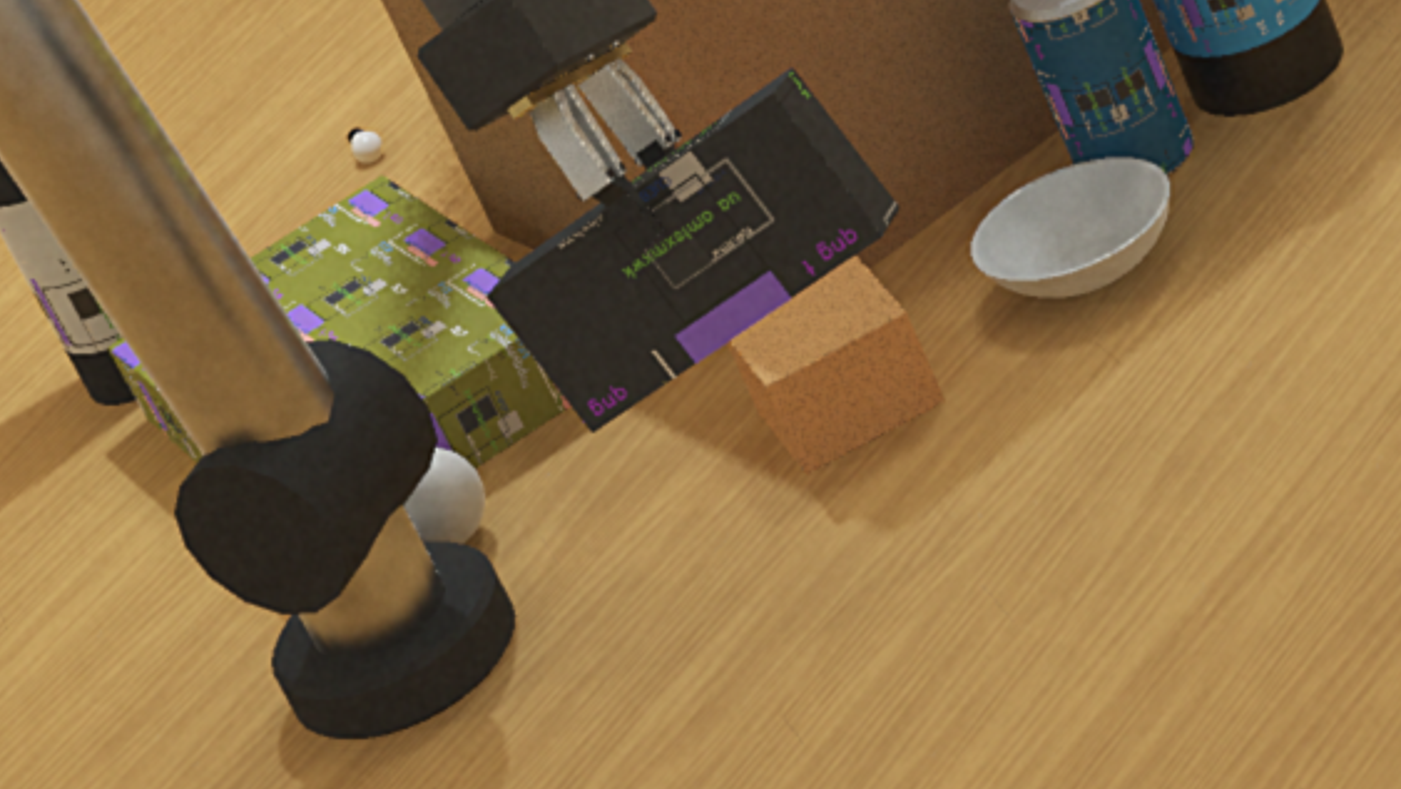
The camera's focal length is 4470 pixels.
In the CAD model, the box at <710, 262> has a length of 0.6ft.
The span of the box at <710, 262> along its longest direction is 0.6ft.
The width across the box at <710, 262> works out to 0.3ft.
